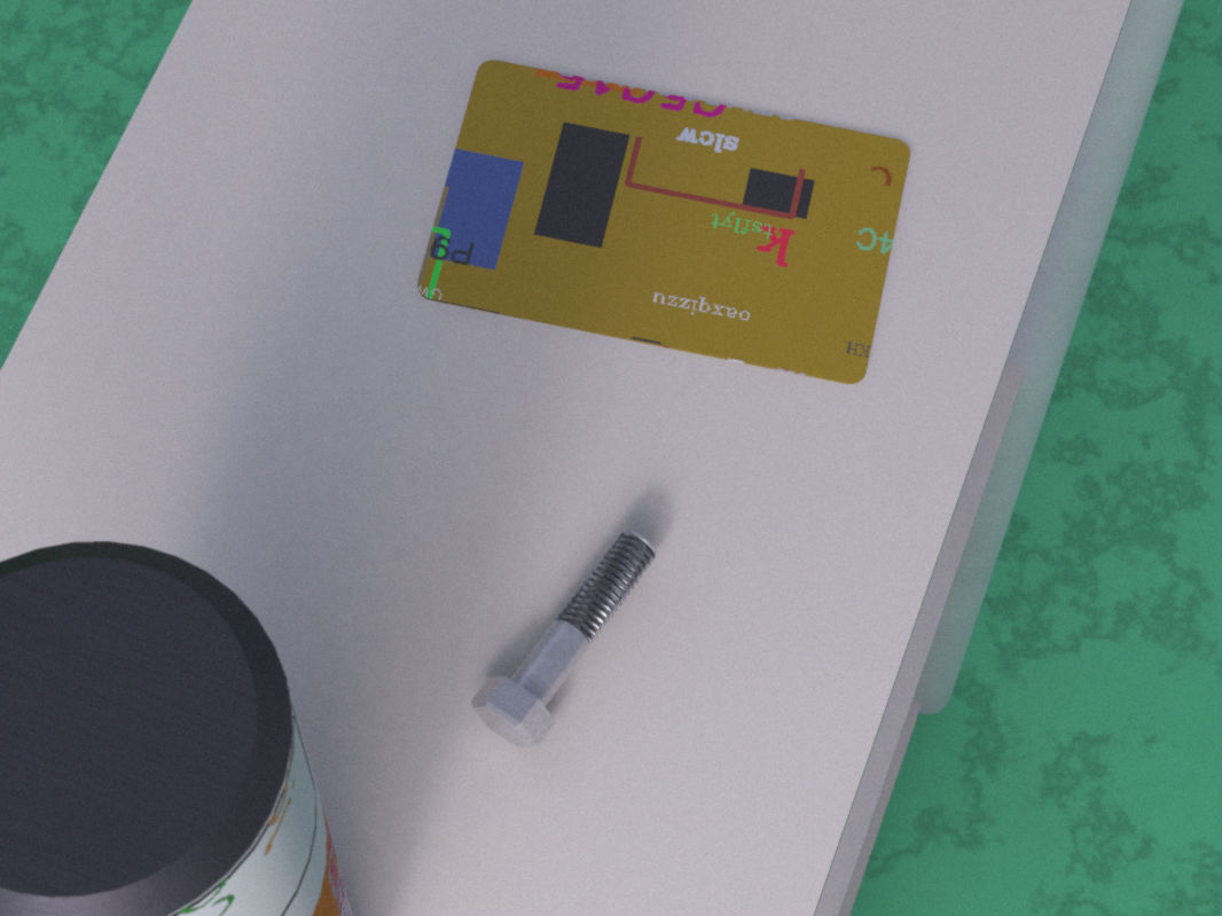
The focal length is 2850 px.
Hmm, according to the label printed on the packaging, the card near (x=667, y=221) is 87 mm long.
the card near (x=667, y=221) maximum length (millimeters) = 87
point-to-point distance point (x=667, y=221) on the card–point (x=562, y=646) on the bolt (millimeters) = 94
